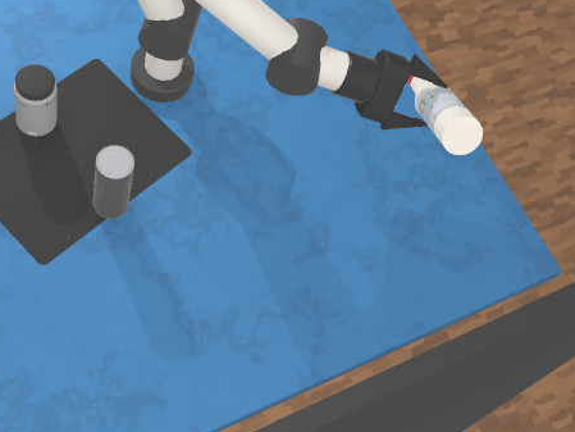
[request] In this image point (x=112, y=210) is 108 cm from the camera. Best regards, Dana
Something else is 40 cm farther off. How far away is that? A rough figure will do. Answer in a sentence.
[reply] That comes to 148 cm.
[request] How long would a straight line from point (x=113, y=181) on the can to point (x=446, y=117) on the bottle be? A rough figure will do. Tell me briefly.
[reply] Straight line: 37 cm.
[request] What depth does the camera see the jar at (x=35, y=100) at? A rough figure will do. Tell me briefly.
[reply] Depth: 106 cm.
